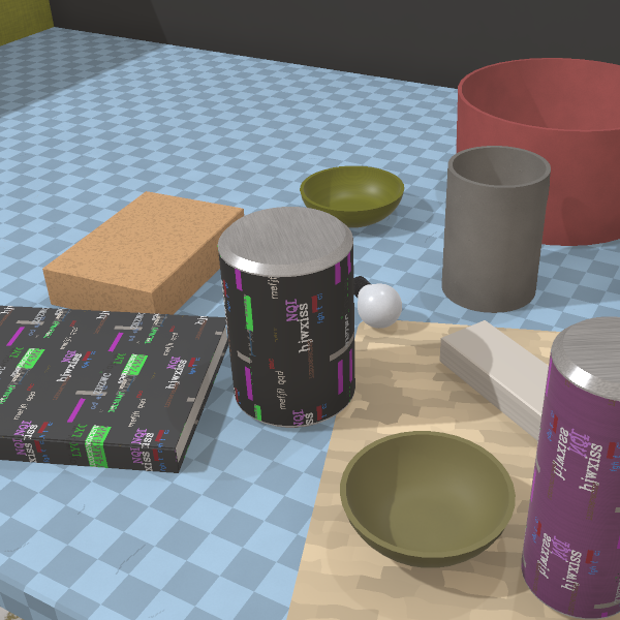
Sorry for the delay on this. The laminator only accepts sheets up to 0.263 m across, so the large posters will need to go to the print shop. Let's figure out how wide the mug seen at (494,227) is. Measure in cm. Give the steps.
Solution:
Depth ~ 58.3 cm
Opposite edges: (444, 226), (542, 231)
Span in pixels = sqrt((542 - 444)**2 + (231 - 226)**2) = 98 px
Focal length ~ 870 px
Physical span = depth * span in pixels / focal length = 58.3 * 98 / 870 = 6.6 cm
